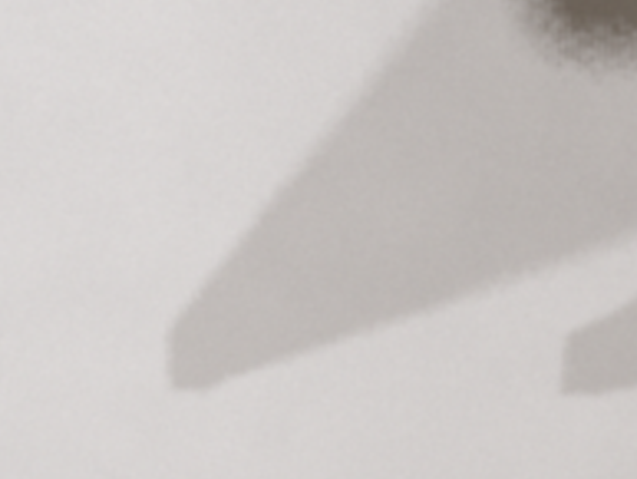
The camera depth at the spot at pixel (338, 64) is 7.7 inches.
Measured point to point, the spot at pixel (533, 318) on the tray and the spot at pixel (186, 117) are 2.4 inches apart.
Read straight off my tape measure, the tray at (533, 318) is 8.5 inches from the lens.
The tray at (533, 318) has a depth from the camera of 8.5 inches.
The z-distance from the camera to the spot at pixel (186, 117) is 7.8 inches.
